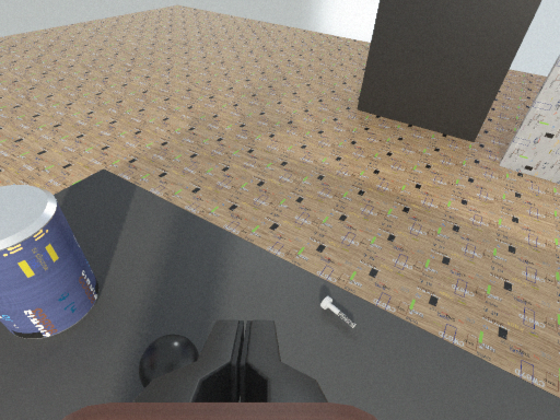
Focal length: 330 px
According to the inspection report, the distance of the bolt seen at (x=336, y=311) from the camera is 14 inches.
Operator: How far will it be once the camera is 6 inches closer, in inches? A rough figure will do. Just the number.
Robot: 8
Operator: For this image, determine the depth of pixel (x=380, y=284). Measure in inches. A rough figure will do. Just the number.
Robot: 63
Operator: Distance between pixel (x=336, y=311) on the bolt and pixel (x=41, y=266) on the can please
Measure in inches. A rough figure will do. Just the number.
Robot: 11
